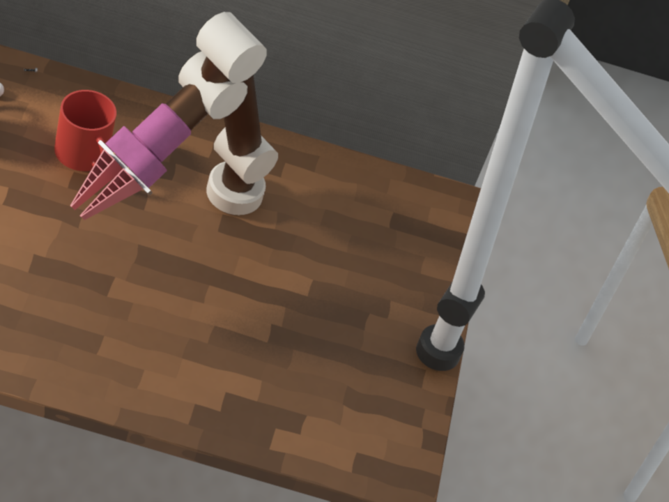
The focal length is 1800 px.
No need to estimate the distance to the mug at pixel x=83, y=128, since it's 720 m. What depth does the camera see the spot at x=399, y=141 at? About 3.34 m.
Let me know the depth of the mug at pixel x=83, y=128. 720 m can't be right. It looks like about 2.76 m.
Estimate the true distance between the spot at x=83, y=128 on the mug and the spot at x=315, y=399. About 0.55 m.
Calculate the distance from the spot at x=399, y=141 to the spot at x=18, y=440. About 0.89 m.
